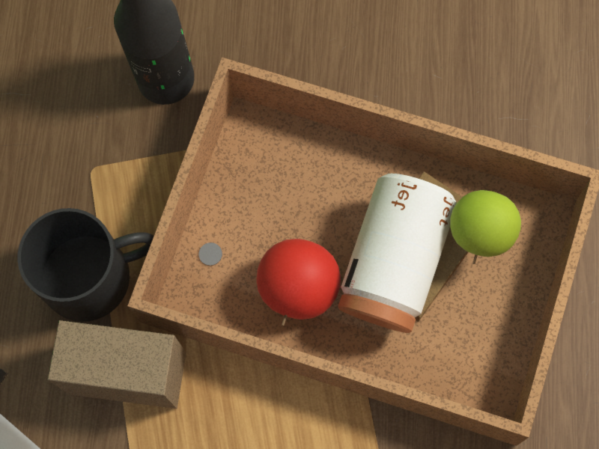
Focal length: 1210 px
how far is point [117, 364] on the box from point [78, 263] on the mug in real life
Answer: 15.8 centimeters
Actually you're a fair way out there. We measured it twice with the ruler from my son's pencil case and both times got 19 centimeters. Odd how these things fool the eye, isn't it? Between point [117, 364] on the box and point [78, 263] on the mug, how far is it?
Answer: 19 centimeters
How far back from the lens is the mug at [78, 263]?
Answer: 144.2 centimeters
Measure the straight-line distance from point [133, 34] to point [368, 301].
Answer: 39 centimeters
